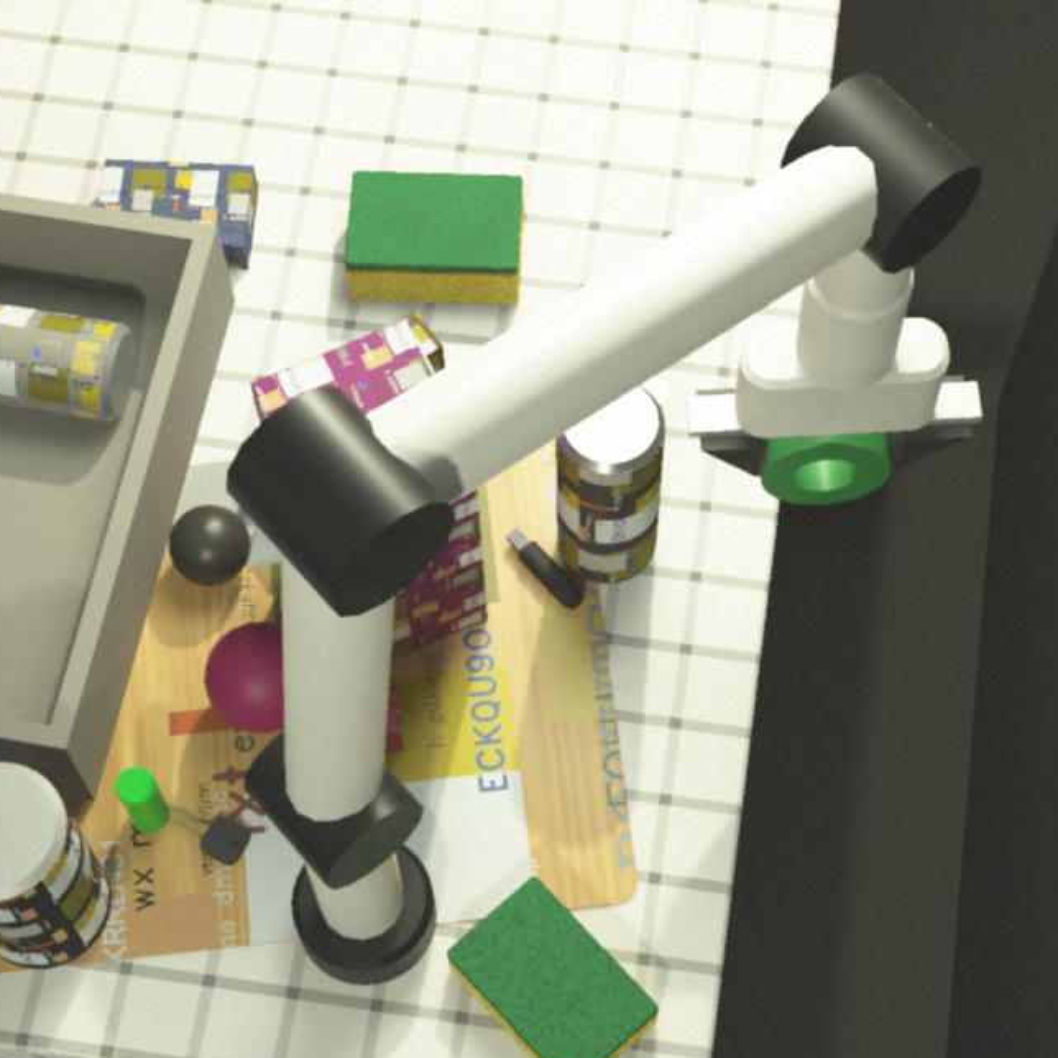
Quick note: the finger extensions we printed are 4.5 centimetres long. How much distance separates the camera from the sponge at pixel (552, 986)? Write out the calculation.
Real span ~ 6.1 cm
Edge pixels: (504, 1029), (599, 943)
Apparent span = sqrt((599 - 504)**2 + (1029 - 943)**2) = 128 px
Focal length ~ 2320 px
Distance = focal length * real span / apparent span = 2320 * 6.1 / 128 = 110.6 cm
